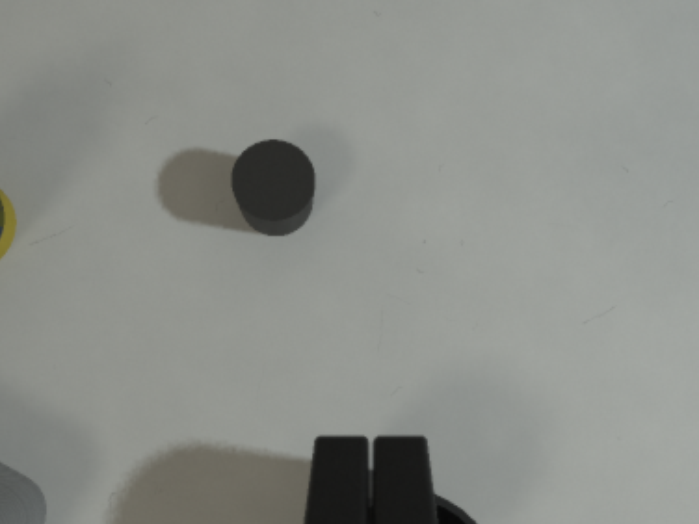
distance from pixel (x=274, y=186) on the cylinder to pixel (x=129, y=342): 11.8 cm
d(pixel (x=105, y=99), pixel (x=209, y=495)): 22.3 cm
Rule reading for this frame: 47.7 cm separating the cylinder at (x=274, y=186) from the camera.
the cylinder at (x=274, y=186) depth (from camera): 47.7 cm
